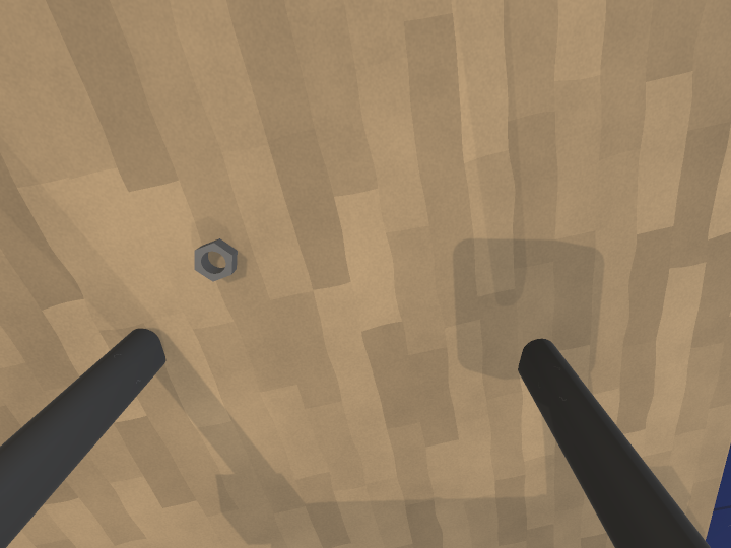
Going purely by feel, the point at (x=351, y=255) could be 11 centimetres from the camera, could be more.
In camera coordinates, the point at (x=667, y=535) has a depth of 4.9 centimetres.
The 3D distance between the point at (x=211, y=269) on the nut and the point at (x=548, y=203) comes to 9.8 centimetres.
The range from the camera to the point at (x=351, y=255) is 9.6 centimetres.
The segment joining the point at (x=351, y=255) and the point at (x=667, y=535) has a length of 8.1 centimetres.
